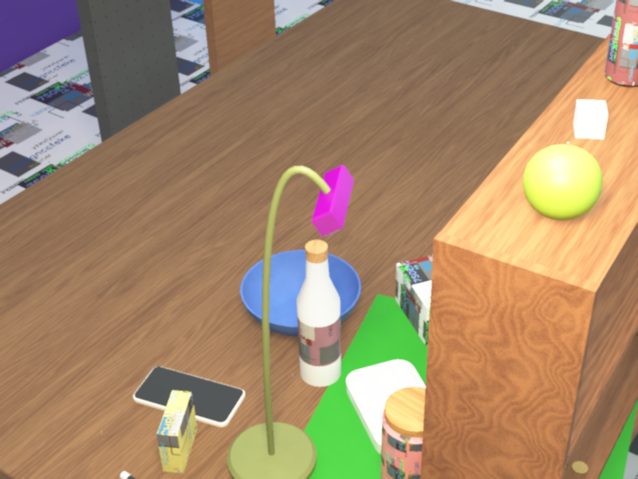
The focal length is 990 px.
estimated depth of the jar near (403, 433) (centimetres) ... 117.3
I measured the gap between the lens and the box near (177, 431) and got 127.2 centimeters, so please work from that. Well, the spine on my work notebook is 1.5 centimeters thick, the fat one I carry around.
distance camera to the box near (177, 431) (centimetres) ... 127.2
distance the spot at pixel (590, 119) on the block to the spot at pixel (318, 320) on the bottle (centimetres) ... 48.2
